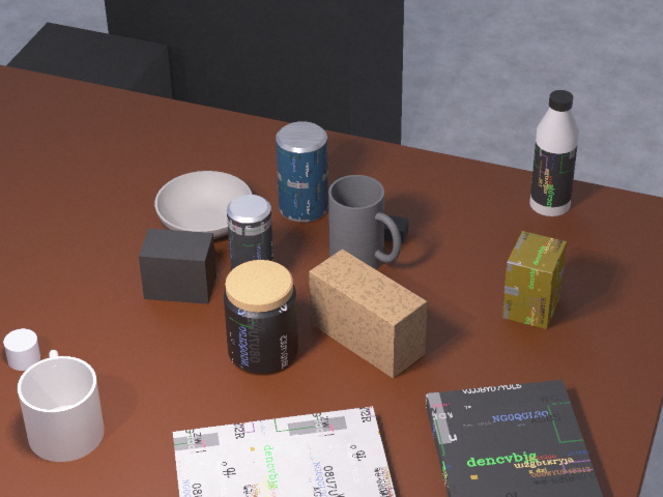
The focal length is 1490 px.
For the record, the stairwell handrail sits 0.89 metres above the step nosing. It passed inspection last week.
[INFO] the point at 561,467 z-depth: 1.6 metres
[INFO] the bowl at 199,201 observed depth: 2 metres
